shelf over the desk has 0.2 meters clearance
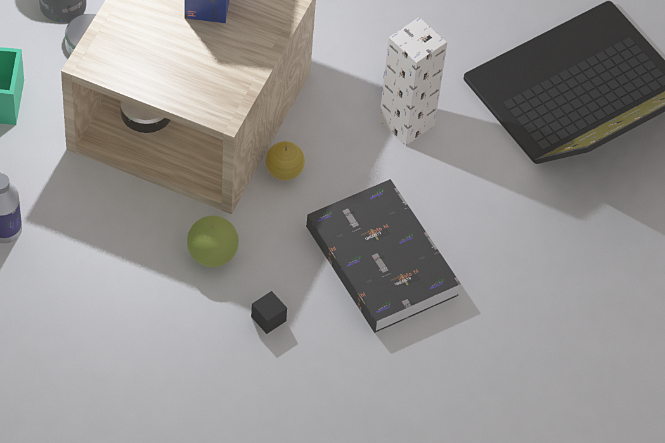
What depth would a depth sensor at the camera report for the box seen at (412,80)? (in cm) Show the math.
Real span ~ 9.0 cm
Edges: (384, 77), (439, 85)
Span in pixels = sqrt((439 - 384)**2 + (85 - 77)**2) = 56 px
Focal length ~ 2380 px
Depth = focal length * real span / span in pixels = 2380 * 9.0 / 56 = 382.5 cm
